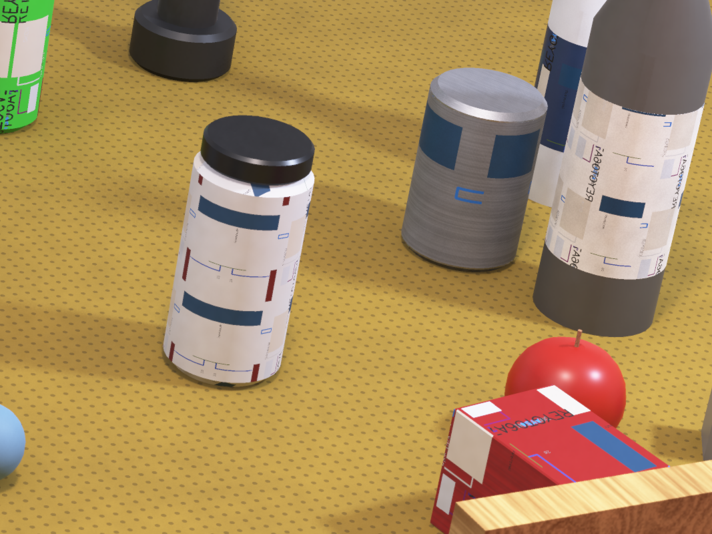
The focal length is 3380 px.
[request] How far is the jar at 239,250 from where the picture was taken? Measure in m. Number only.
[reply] 1.88
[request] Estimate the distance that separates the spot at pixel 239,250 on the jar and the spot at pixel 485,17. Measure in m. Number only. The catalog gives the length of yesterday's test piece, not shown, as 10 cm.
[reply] 0.67
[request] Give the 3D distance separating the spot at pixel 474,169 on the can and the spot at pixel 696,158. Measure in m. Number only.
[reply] 0.31
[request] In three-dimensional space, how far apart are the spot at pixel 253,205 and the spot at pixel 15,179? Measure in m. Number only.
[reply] 0.3
